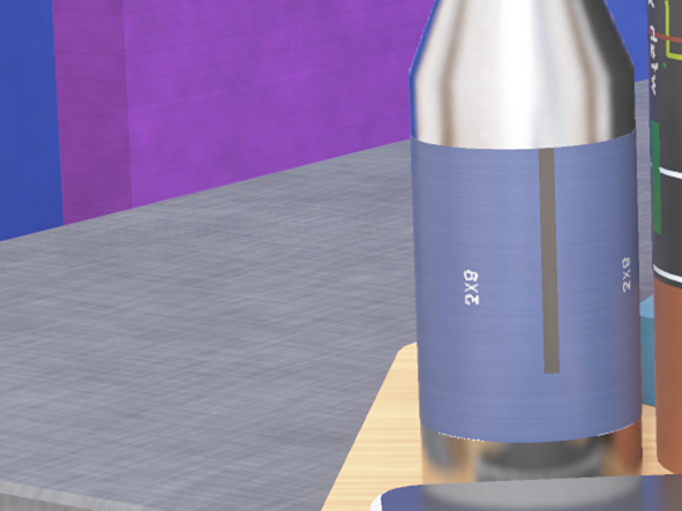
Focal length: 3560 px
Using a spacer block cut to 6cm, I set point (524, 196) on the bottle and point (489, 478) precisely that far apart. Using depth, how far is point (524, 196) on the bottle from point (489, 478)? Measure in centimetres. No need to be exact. 6cm
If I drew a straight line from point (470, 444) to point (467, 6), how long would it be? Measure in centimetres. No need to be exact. 9cm
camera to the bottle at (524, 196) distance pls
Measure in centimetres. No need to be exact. 72cm from the camera.
